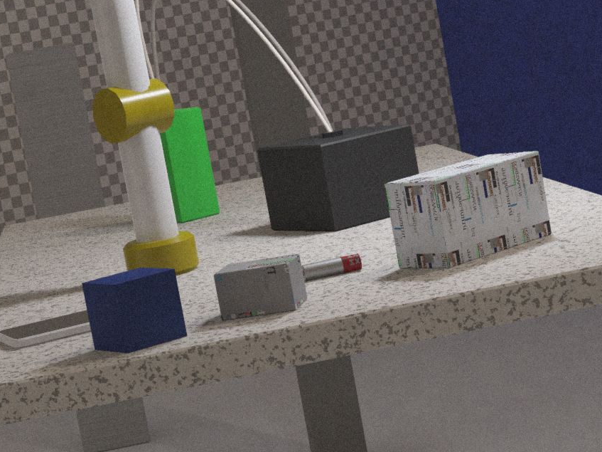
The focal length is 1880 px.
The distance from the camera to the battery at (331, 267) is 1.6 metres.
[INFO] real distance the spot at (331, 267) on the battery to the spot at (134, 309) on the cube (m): 0.24
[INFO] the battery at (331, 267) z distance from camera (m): 1.6
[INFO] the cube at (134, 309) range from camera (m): 1.41
